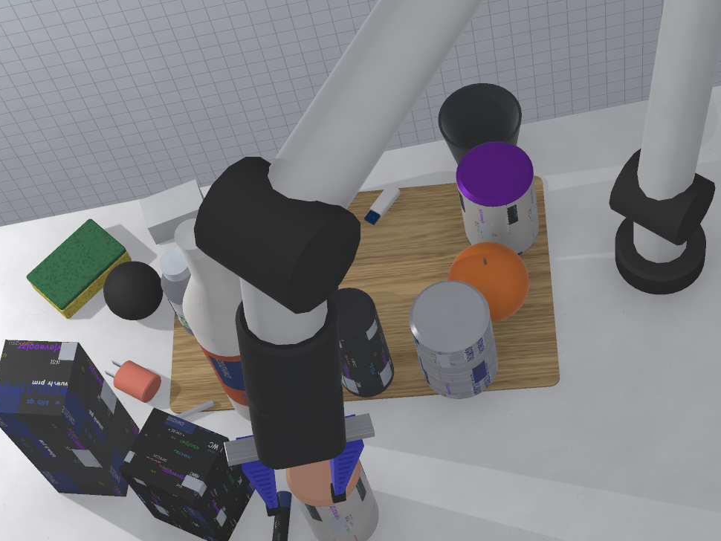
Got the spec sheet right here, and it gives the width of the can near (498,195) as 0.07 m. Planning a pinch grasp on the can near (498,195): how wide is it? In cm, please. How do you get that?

Physical size ~ 7.0 cm (your figure)
Answer: 7.0 cm
